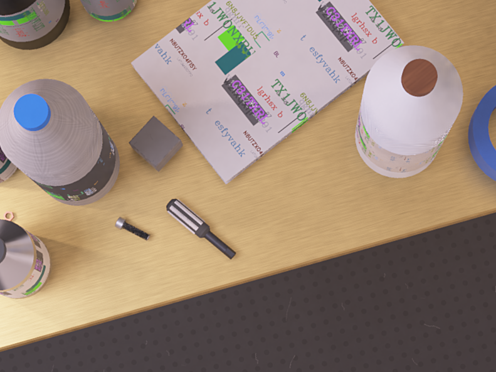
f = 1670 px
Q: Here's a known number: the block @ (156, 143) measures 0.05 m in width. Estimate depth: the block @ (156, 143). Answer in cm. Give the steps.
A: Physical size ~ 5.0 cm (your figure)
Edge pixels: (140, 129), (171, 157)
Size in pixels = sqrt((171 - 140)**2 + (157 - 129)**2) = 42 px
Depth = focal length * physical size / size in pixels = 1670 * 5.0 / 42 = 198.8 cm
